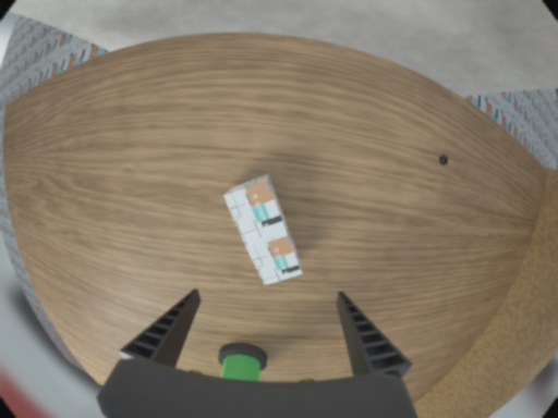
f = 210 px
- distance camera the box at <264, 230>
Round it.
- Approx. 21 centimetres.
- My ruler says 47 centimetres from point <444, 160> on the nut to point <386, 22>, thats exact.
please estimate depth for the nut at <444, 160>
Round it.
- Approx. 22 centimetres.
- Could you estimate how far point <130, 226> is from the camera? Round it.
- Approx. 24 centimetres.
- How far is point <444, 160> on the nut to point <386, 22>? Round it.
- 47 centimetres.
